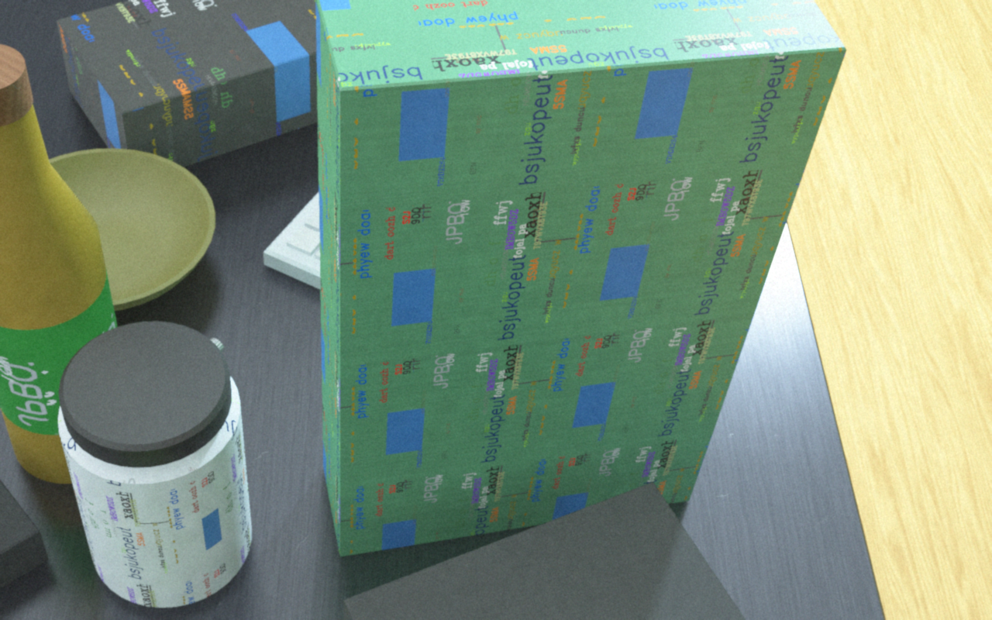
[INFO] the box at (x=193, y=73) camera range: 77.8 centimetres
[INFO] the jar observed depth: 52.2 centimetres
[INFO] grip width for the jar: 7.1 centimetres
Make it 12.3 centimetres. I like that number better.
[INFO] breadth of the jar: 7.1 centimetres
